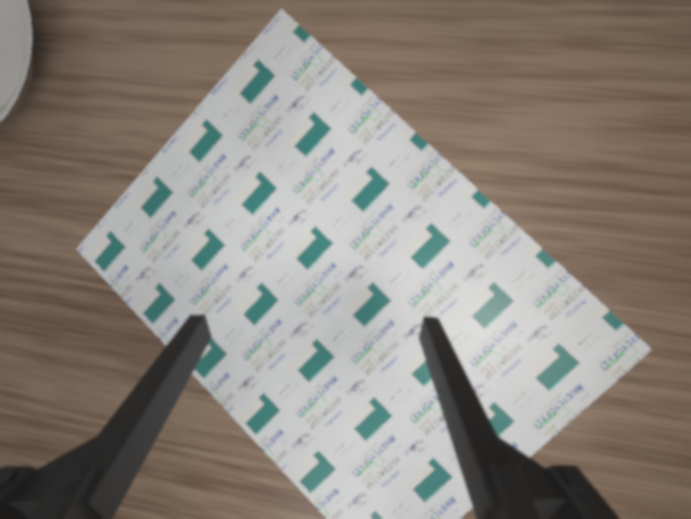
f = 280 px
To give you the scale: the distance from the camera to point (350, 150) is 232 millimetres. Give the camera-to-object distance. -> 232 millimetres.
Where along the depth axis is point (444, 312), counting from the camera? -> That's 226 millimetres.
